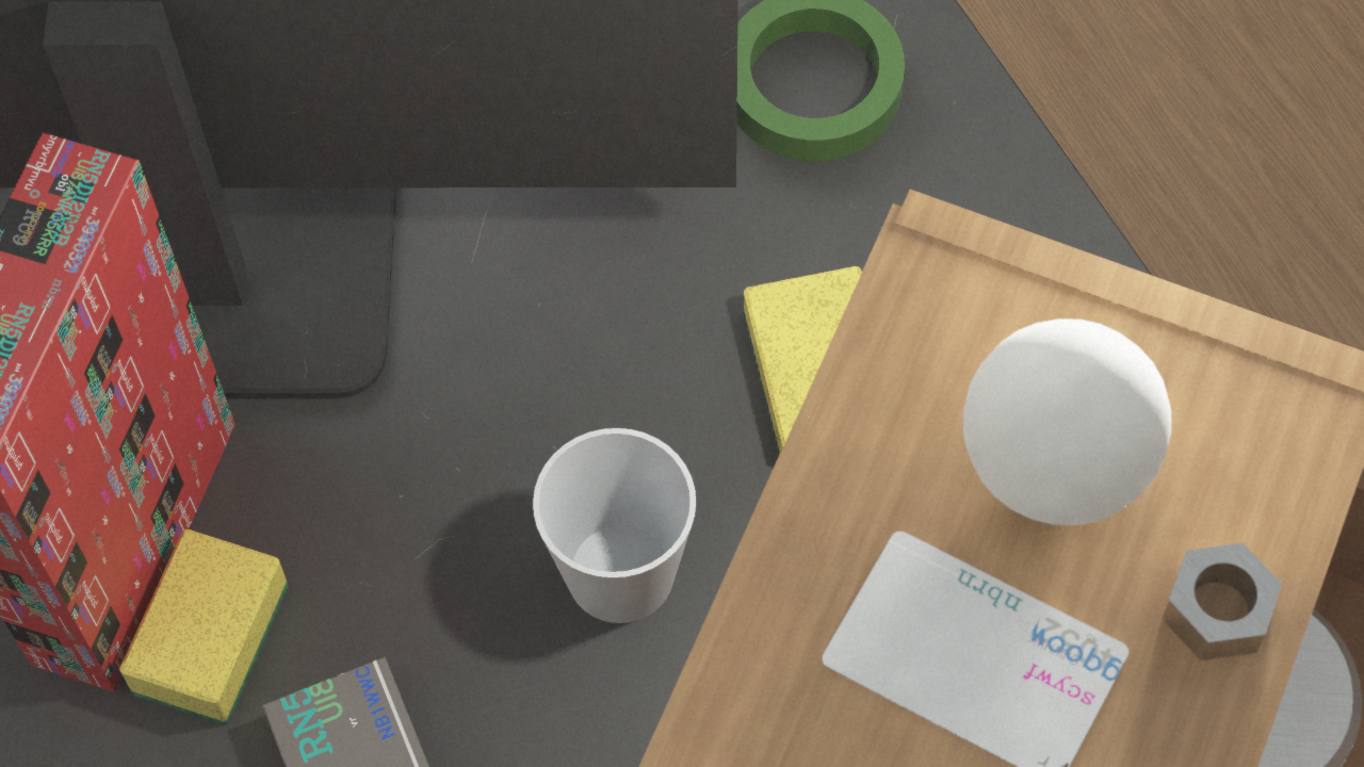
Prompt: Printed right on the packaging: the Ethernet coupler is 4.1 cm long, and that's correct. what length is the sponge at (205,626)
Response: 9.2 cm

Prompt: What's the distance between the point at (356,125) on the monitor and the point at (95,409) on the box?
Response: 22 cm

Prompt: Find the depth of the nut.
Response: 90.7 cm

